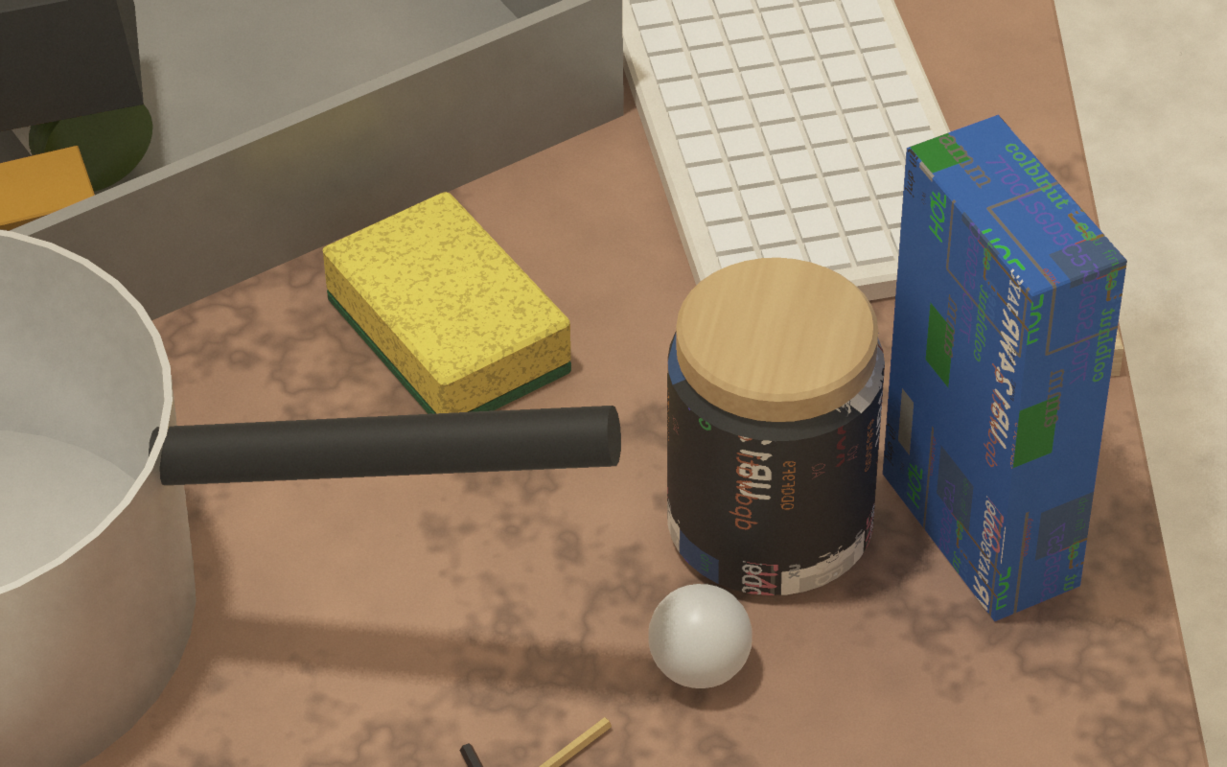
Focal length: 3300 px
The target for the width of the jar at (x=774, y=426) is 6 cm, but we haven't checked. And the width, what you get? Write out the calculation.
Distance ≈ 125.5 cm
Opposite edges: (667, 426), (880, 426)
Size in pixels = 880 − 667 = 213 px
Actual size = distance × size in pixels ÷ focal length = 125.5 × 213 ÷ 3300 = 8.1 cm
